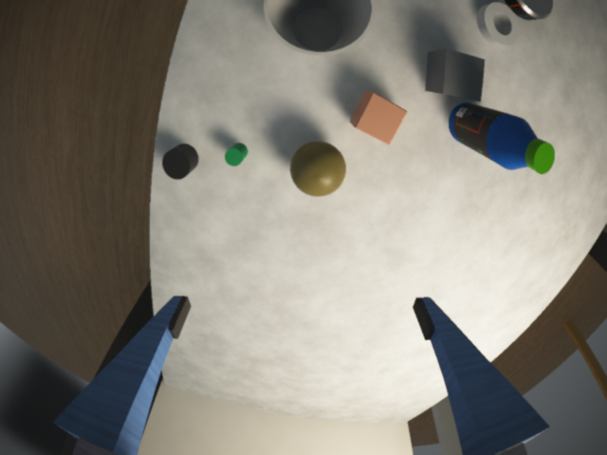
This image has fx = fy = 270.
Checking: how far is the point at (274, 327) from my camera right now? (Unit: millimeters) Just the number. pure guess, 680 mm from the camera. 505
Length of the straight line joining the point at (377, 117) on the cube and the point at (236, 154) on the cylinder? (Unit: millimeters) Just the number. 166
